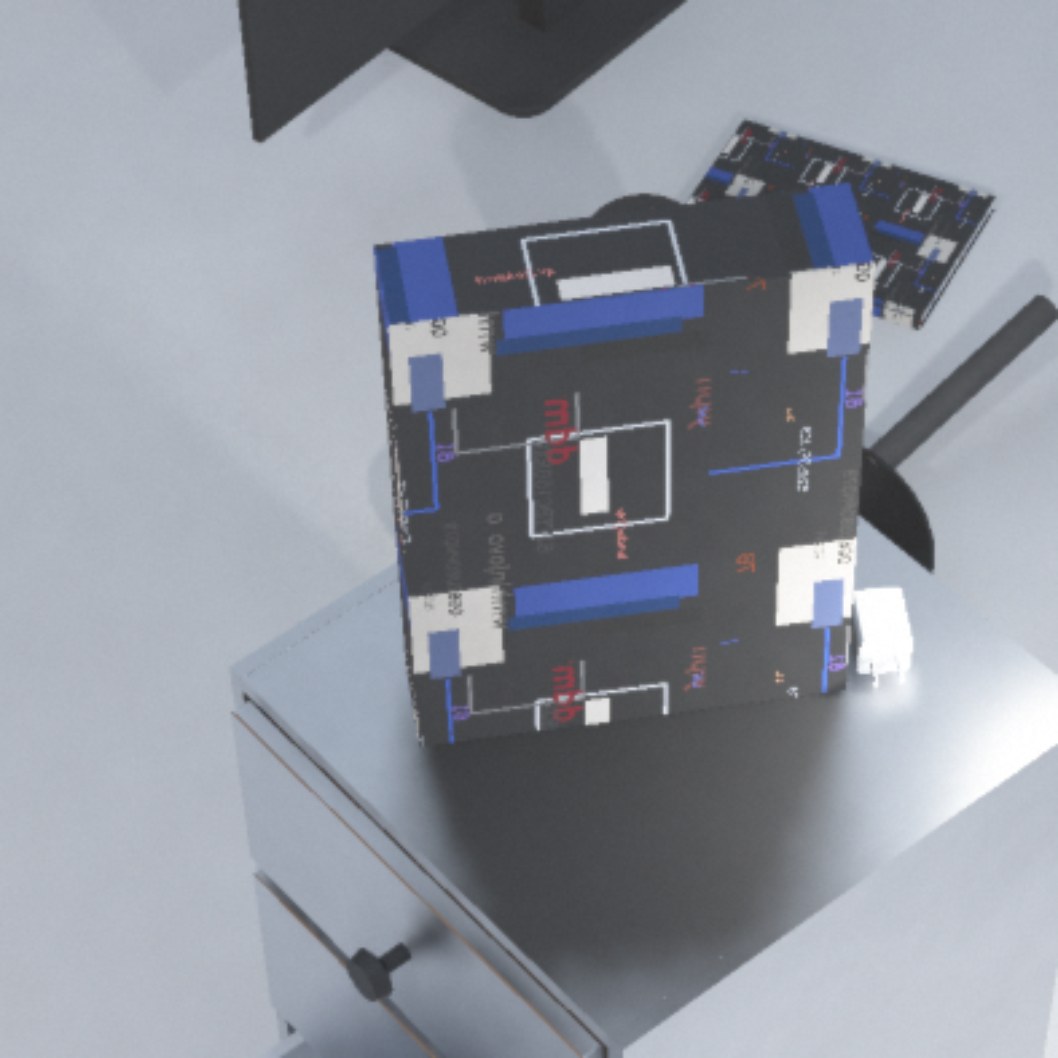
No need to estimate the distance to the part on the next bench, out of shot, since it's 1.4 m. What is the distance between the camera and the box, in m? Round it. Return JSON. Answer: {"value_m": 1.6}
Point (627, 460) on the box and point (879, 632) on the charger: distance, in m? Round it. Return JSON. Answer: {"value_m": 0.2}
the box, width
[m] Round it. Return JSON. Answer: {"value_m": 0.2}
